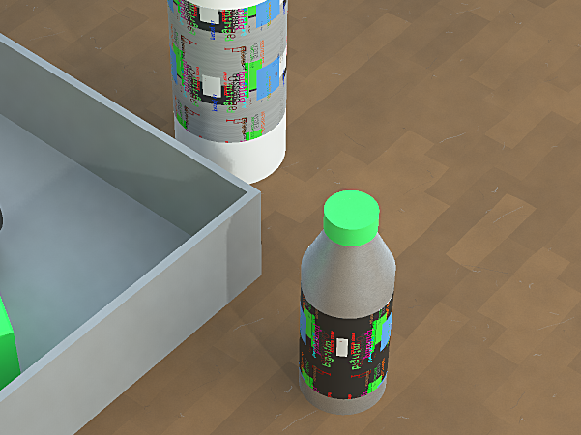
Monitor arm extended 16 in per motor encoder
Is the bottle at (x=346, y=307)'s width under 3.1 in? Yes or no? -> yes
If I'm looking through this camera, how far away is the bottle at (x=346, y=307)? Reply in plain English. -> The depth is 35.3 in.
